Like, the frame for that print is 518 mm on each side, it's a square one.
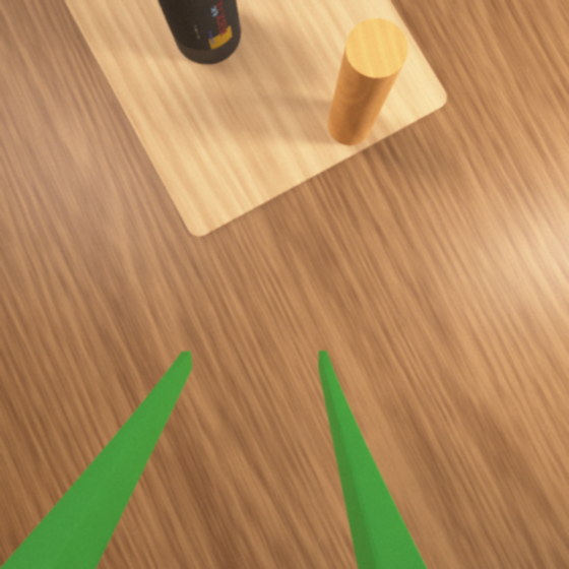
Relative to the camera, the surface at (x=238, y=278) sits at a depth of 252 mm.
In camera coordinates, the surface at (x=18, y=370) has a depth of 248 mm.
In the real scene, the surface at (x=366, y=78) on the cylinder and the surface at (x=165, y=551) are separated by 355 mm, point to point.
